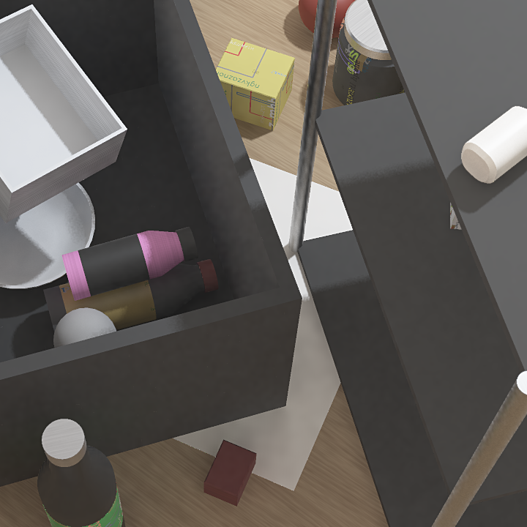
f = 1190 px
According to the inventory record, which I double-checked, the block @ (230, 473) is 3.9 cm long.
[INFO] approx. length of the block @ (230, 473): 3.9 cm
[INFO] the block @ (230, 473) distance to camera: 85.3 cm
